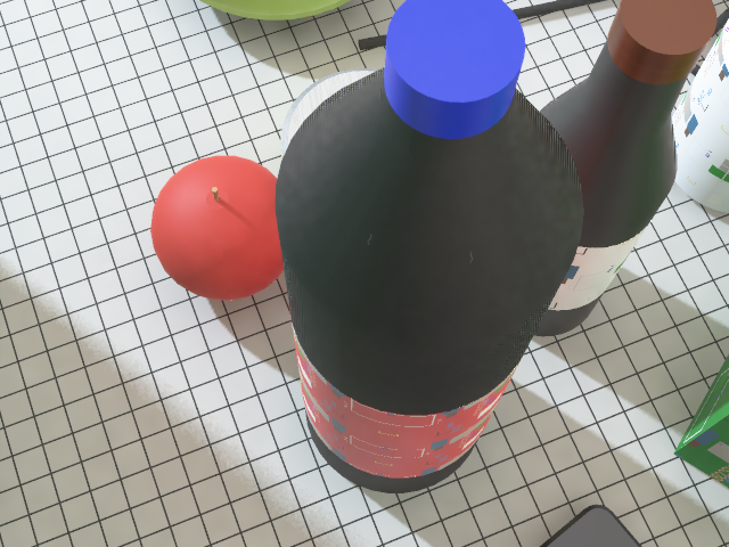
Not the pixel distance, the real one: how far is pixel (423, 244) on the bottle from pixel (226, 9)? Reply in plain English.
Going straight from pixel (423, 244) on the bottle to pixel (226, 9) covers 0.344 m.
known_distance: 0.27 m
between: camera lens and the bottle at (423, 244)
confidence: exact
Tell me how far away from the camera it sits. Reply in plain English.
The depth of the bottle at (423, 244) is 0.27 m.
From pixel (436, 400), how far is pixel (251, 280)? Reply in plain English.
Measured in 3D, the distance from pixel (436, 400) to pixel (251, 280) is 0.183 m.
